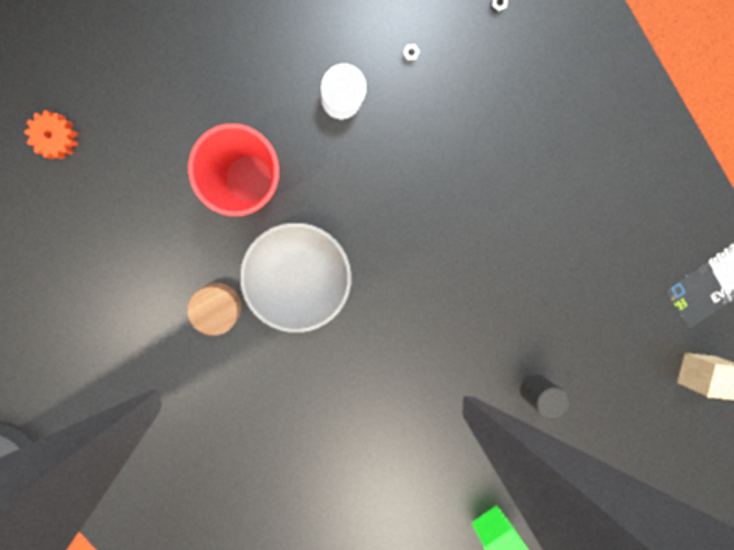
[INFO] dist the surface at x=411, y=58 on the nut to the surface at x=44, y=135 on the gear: 363 mm.
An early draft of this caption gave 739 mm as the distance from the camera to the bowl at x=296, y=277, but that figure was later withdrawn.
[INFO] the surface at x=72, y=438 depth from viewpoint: 77 mm.
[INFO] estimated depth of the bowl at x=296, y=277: 412 mm.
